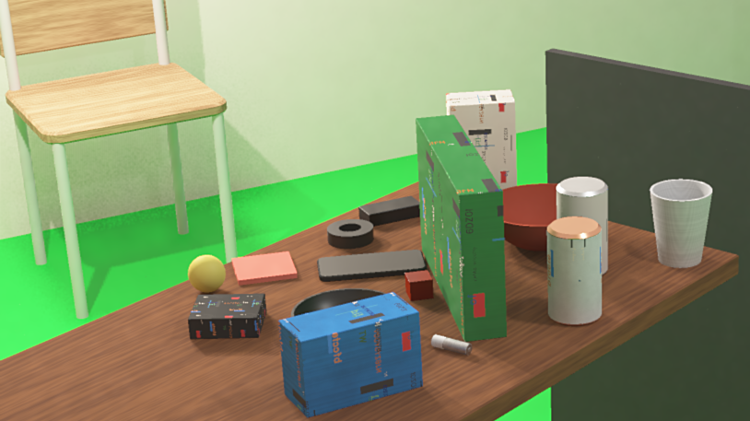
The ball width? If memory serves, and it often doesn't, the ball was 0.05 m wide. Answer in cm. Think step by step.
Depth ≈ 215.0 cm
Edge pixels: (188, 273), (225, 273)
Apparent size = 225 - 188 = 37 px
Focal length ≈ 1650 px
Physical size = depth · apparent size / focal length = 215.0 · 37 / 1650 = 4.8 cm
